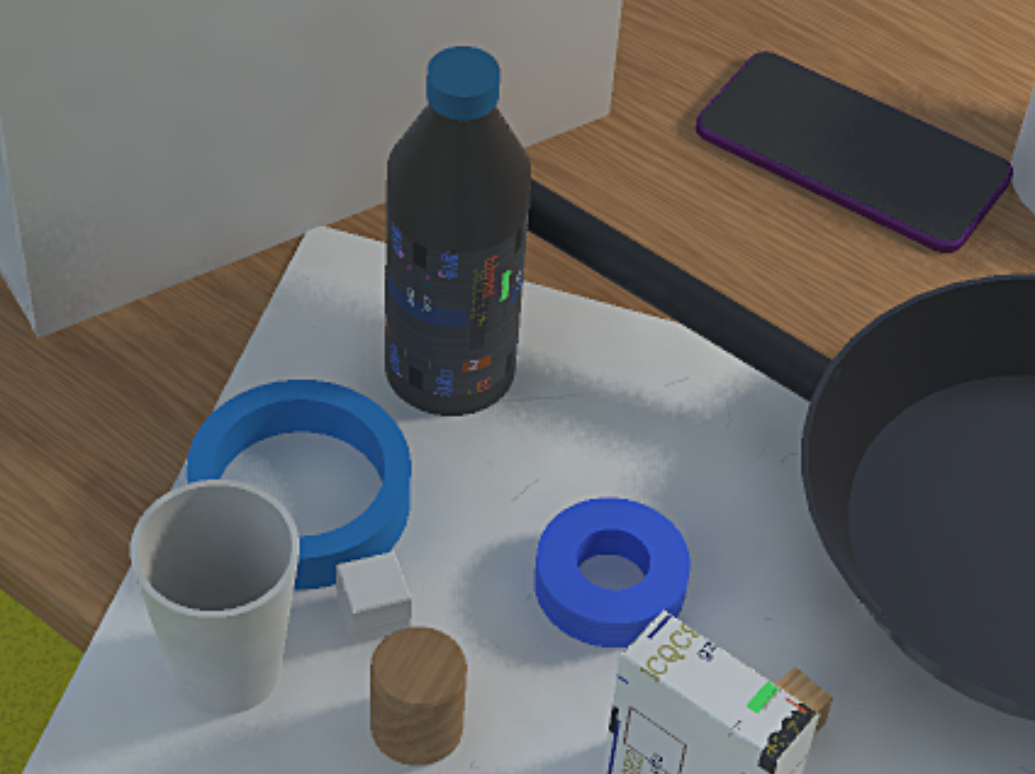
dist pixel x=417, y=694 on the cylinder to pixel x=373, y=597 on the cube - 6.8 cm
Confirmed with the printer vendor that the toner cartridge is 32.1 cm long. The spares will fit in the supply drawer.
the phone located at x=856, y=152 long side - 14.9 cm
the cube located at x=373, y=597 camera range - 99.2 cm
